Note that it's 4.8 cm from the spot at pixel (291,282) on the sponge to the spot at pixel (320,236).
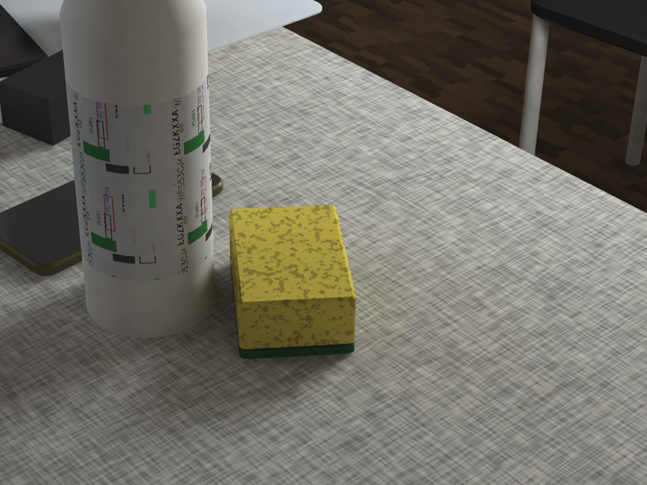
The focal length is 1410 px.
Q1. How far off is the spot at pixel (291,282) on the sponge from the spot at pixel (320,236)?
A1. 4.8 cm

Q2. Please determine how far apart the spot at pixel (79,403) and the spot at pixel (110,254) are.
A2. ~8 cm

